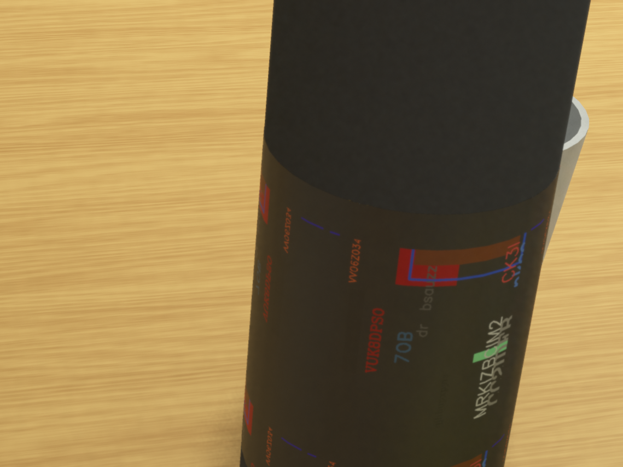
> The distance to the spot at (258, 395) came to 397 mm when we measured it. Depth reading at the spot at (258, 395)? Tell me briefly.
Using the given value, 397 mm.
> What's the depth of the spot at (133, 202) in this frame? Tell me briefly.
607 mm.
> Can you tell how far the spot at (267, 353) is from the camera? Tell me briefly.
Depth: 387 mm.
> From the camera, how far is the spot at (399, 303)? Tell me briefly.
357 mm.
